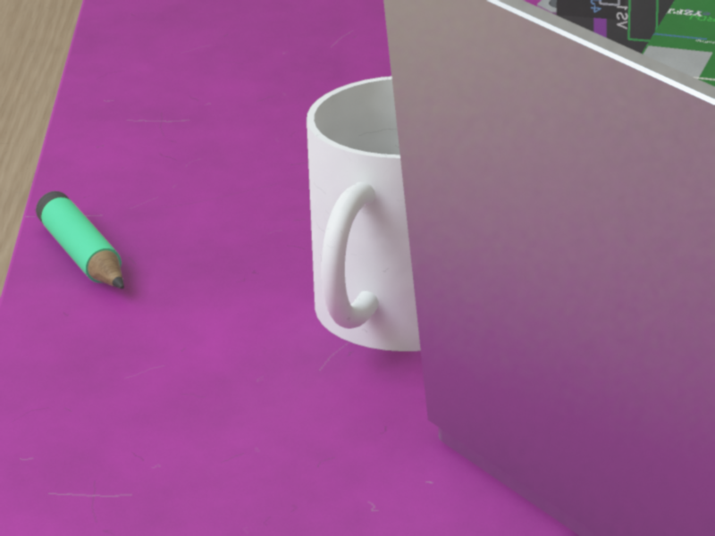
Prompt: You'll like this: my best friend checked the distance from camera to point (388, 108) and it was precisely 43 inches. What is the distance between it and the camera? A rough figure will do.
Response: 43 inches.

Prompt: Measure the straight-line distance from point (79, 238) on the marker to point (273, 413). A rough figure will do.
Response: About 6 inches.

